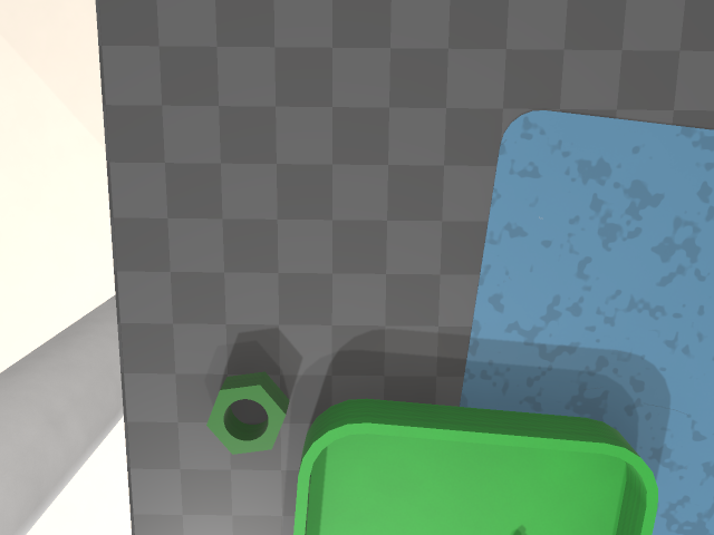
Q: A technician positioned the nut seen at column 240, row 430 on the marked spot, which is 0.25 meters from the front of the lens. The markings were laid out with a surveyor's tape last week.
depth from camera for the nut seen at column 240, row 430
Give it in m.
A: 0.25
